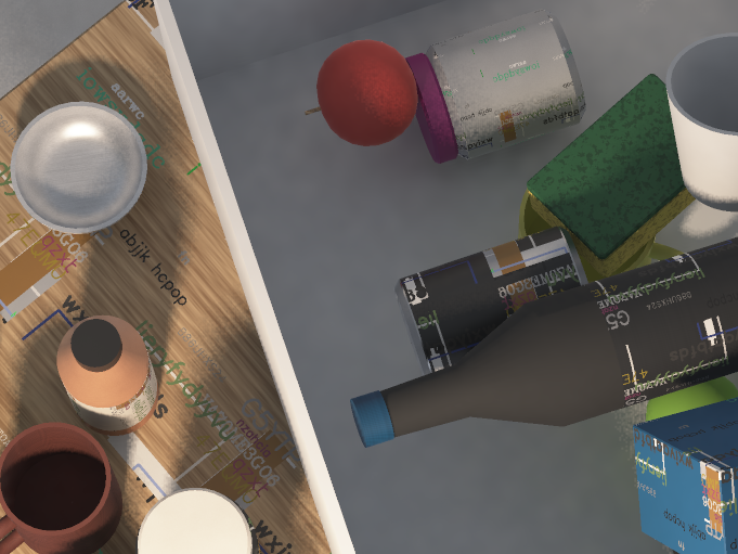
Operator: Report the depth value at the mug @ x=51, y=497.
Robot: 8.1ft
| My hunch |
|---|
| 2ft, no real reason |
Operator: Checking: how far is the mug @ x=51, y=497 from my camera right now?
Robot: 8.1ft
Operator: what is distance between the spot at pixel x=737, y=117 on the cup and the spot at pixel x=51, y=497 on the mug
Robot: 1.6ft
